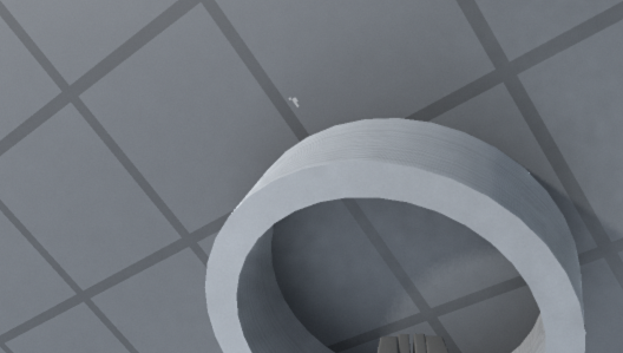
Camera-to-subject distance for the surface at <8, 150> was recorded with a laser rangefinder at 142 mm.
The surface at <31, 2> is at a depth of 123 mm.
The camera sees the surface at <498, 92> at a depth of 102 mm.
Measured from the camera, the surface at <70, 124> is 133 mm away.
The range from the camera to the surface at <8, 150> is 142 mm.
